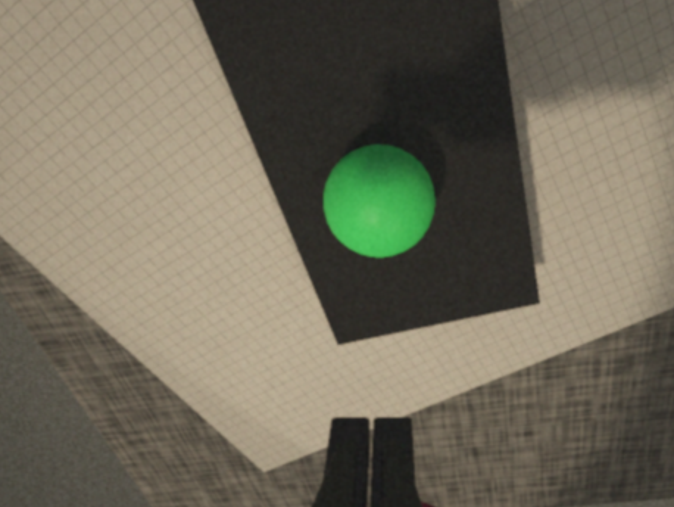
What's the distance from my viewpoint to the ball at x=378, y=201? 20.7 centimeters
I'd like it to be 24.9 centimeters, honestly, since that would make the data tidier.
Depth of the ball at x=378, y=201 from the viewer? 20.7 centimeters
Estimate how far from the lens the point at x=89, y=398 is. 44.7 centimeters
